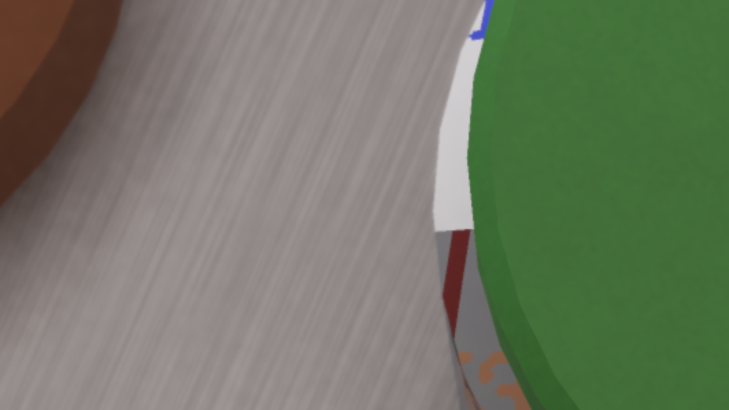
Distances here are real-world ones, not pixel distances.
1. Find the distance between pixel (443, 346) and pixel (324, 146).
about 0.03 meters
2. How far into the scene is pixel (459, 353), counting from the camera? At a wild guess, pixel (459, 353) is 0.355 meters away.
about 0.249 meters
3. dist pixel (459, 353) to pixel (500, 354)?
about 0.005 meters
